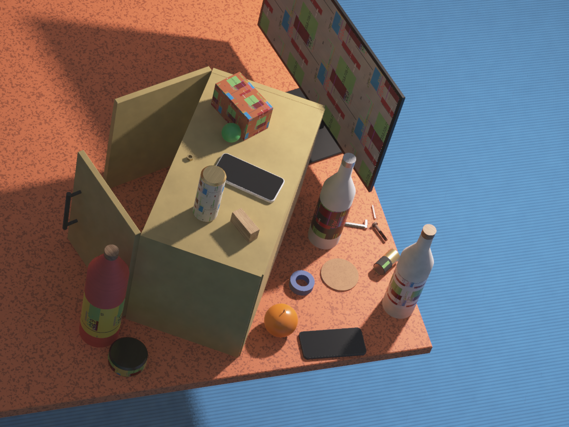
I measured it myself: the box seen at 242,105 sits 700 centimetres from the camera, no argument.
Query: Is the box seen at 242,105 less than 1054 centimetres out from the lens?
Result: Yes.
